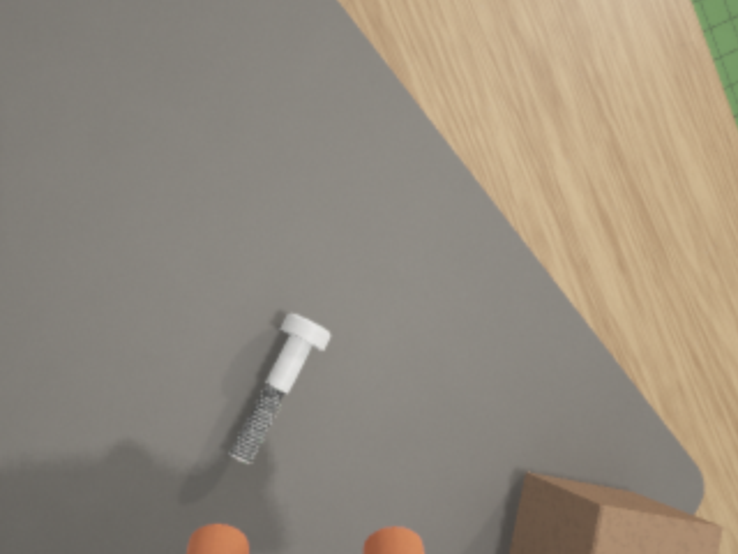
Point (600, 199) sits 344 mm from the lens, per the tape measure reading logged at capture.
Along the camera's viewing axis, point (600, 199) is 344 mm out.
